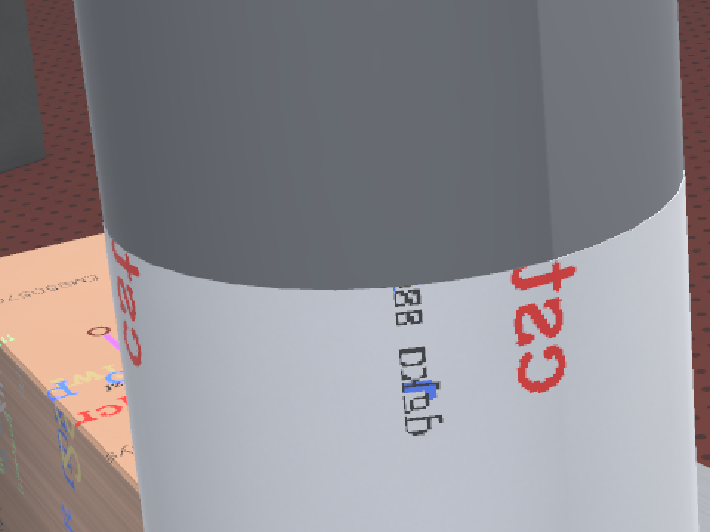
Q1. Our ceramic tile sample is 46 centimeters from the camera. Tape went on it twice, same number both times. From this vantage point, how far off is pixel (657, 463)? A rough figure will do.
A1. Roughly 31 centimeters.

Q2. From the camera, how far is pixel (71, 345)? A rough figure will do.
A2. Roughly 50 centimeters.

